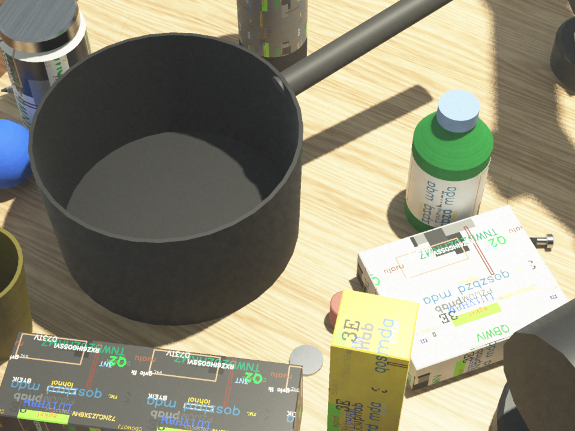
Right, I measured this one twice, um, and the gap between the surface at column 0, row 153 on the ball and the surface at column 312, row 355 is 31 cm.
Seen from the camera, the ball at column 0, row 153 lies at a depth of 92 cm.
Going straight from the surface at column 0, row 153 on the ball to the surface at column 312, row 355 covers 31 cm.
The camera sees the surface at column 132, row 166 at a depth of 97 cm.
